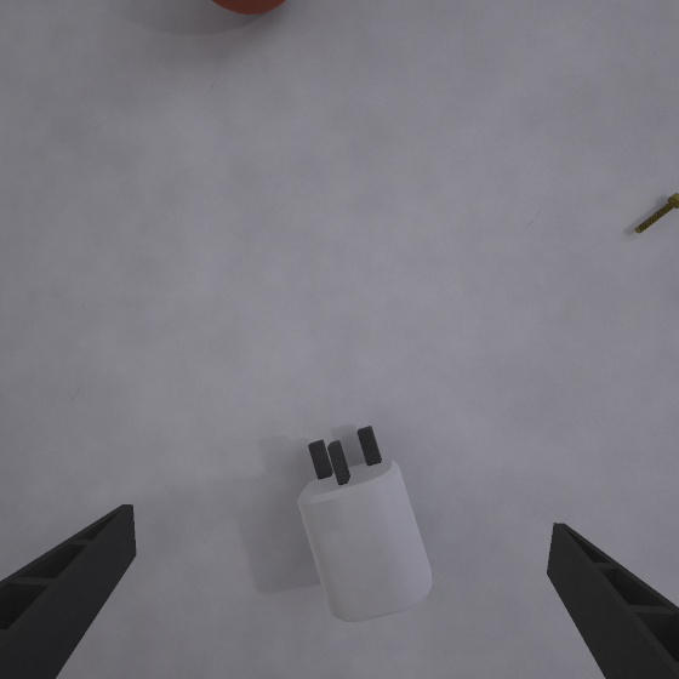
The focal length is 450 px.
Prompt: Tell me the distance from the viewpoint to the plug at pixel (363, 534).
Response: 6.4 inches

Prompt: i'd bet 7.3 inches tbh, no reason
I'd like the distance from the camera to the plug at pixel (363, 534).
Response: 6.4 inches

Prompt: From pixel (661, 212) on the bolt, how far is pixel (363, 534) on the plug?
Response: 6.8 inches

